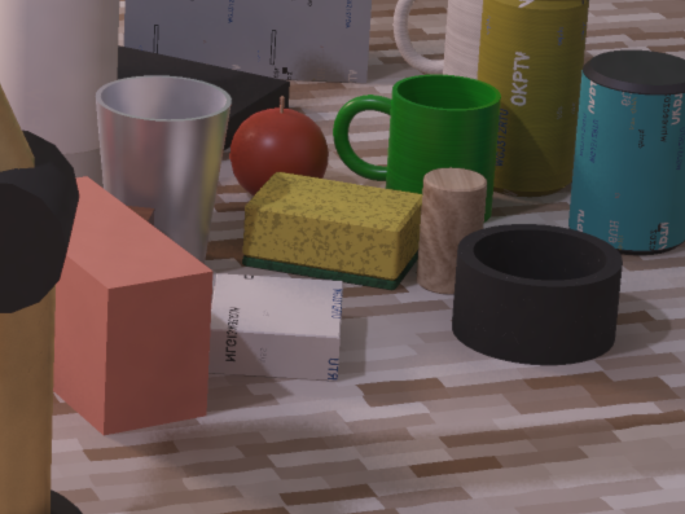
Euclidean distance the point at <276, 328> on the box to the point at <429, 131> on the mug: 0.25 m
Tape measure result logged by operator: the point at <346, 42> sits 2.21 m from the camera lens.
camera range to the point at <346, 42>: 2.21 m
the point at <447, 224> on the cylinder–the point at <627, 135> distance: 0.14 m
